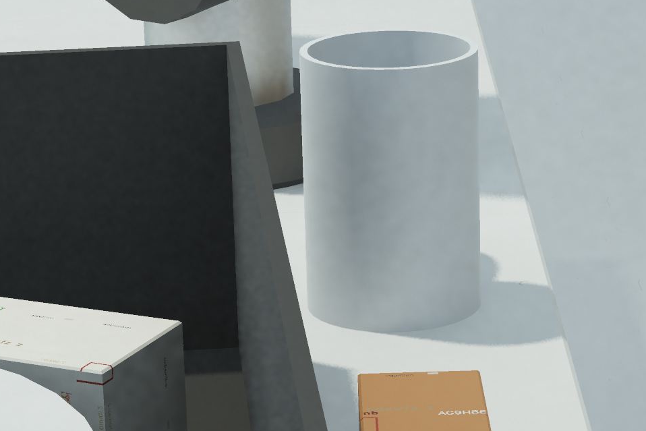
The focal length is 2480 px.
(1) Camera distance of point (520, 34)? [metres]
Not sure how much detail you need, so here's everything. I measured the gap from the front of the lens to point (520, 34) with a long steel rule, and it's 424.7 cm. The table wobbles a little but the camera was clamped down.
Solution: 4.247 metres
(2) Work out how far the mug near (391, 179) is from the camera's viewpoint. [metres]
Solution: 0.94 metres
